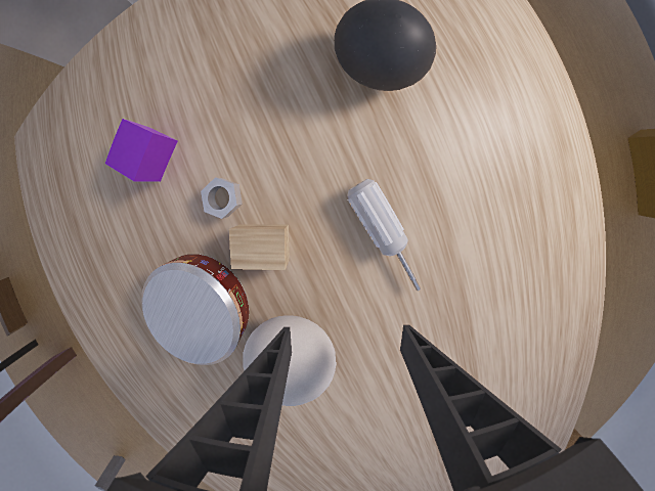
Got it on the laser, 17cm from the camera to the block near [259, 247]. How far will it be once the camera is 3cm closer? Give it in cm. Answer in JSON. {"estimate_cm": 14}
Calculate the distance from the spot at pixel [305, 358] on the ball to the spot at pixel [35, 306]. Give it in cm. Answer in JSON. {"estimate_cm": 237.2}
